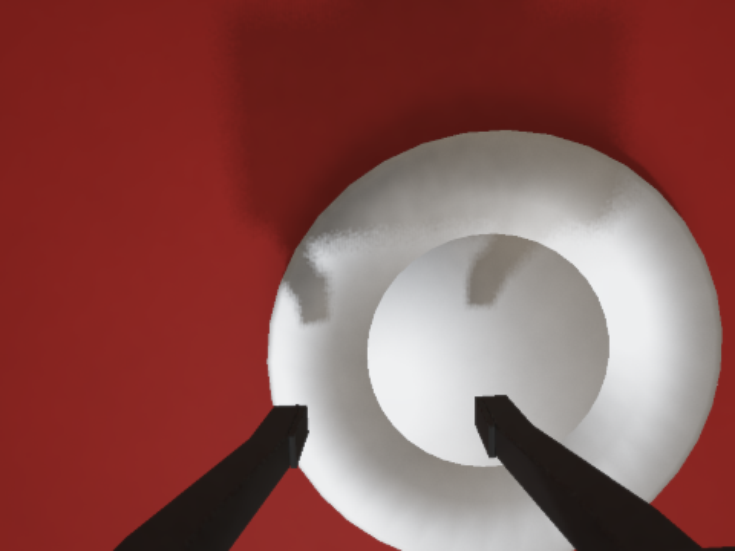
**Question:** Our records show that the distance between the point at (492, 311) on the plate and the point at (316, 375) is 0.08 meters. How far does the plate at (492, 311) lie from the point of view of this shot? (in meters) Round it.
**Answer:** Roughly 0.19 meters

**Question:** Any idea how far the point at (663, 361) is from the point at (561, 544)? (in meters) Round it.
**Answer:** Roughly 0.09 meters

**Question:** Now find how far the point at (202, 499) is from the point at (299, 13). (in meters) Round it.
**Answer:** Roughly 0.17 meters

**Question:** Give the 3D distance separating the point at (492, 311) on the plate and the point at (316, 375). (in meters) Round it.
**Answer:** 0.08 meters

